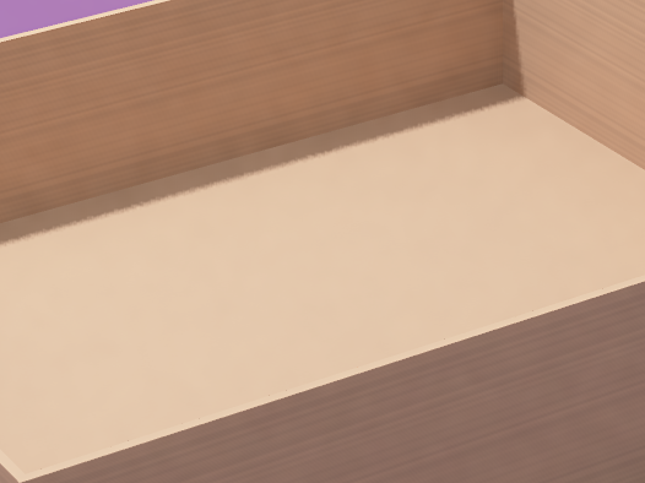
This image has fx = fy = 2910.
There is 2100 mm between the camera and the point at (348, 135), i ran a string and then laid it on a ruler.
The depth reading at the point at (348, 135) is 2100 mm.
